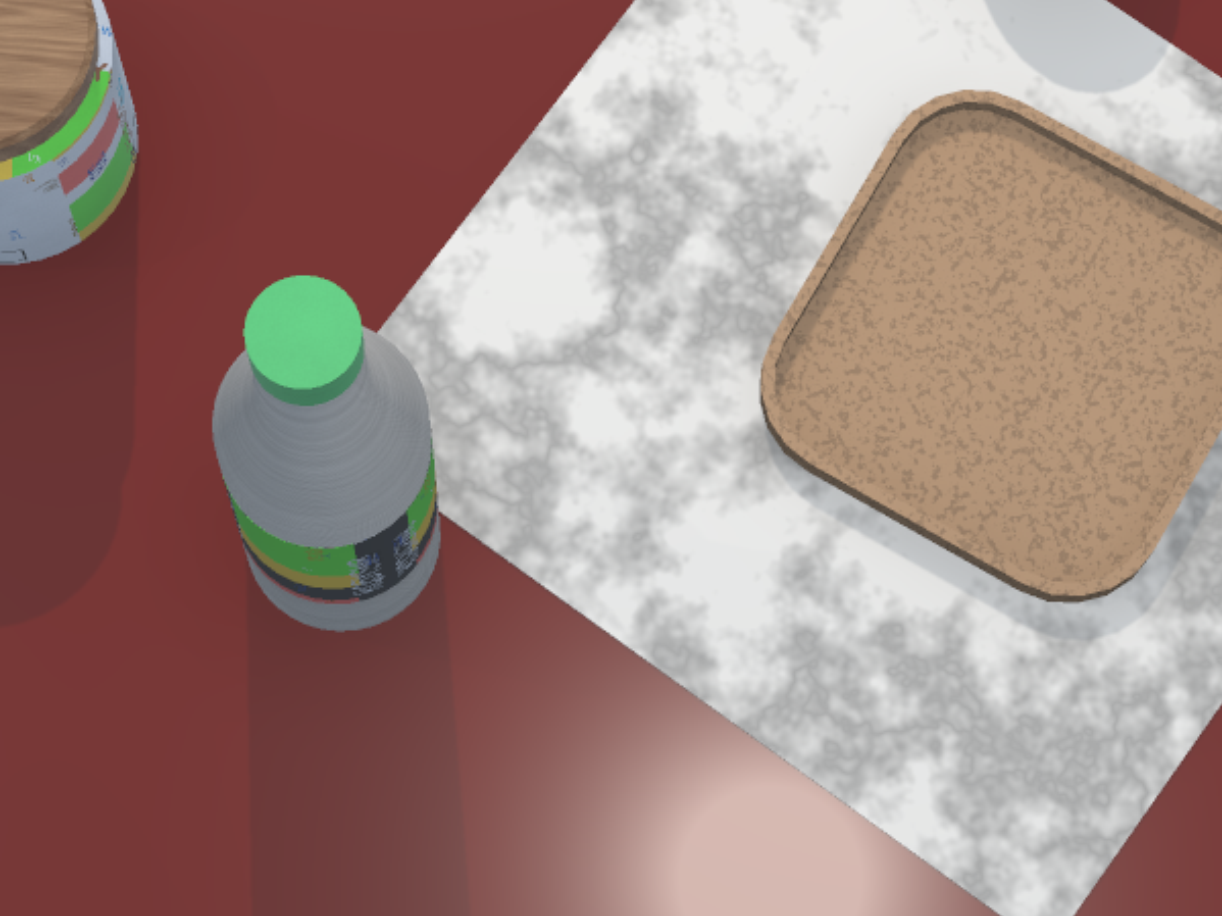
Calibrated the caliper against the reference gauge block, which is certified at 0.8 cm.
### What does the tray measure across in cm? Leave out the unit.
13.3

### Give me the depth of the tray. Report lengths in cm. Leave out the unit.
129.3

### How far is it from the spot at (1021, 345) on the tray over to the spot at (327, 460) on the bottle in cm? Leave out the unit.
27.6

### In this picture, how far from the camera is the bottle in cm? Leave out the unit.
111.2

